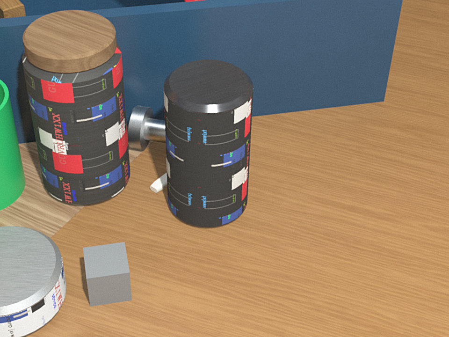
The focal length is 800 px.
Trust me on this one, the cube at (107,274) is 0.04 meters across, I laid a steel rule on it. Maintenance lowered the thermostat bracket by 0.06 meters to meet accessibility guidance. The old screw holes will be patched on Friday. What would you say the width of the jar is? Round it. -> 0.09 meters
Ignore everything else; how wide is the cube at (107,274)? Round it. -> 0.04 meters
